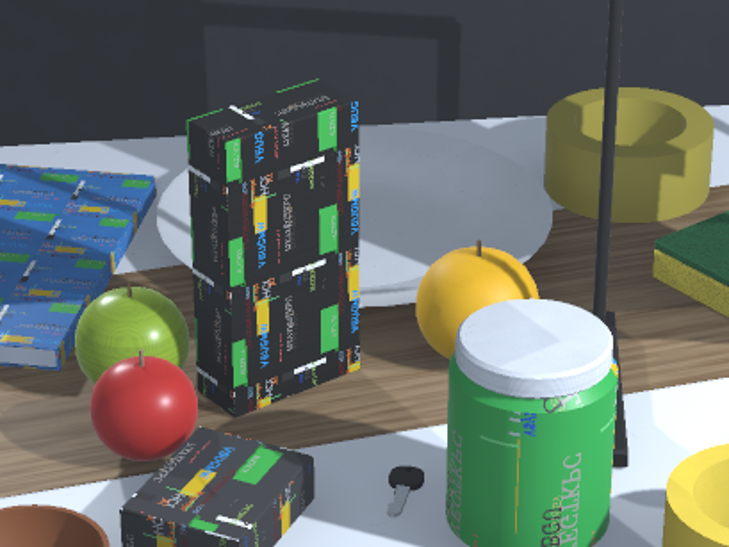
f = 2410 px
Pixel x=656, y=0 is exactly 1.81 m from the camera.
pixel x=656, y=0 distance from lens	1.81 m
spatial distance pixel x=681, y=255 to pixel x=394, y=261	0.17 m
